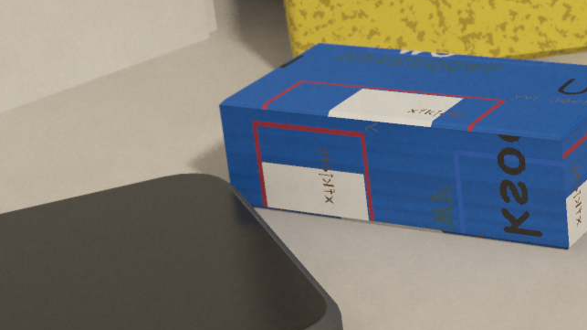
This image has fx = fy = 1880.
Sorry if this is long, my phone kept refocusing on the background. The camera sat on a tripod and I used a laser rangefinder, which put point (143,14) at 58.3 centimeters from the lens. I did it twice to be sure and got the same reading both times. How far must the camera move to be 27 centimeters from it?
31.3 centimeters

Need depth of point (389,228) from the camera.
44.3 centimeters

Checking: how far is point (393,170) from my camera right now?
43.6 centimeters

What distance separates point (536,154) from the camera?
41.3 centimeters

